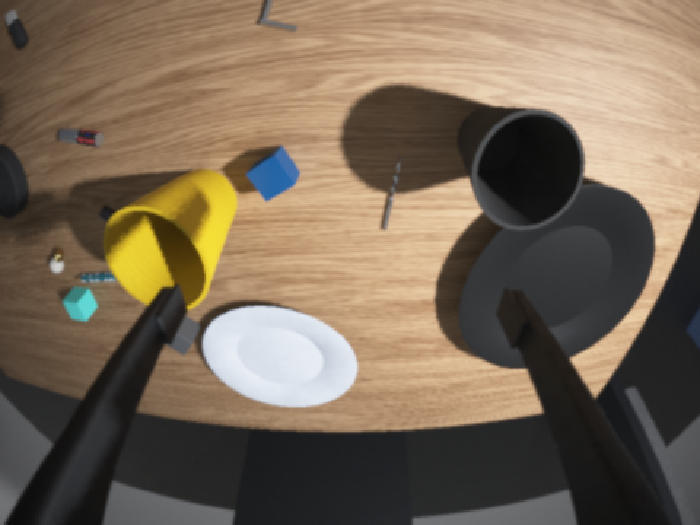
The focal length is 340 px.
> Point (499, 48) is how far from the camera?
Measured from the camera, point (499, 48) is 20.5cm away.
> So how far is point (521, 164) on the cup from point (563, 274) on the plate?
The segment joining point (521, 164) on the cup and point (563, 274) on the plate has a length of 14.8cm.
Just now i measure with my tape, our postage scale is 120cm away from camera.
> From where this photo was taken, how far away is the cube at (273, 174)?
The range from the camera to the cube at (273, 174) is 24.1cm.
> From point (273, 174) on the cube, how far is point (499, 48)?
The distance from point (273, 174) on the cube to point (499, 48) is 19.4cm.
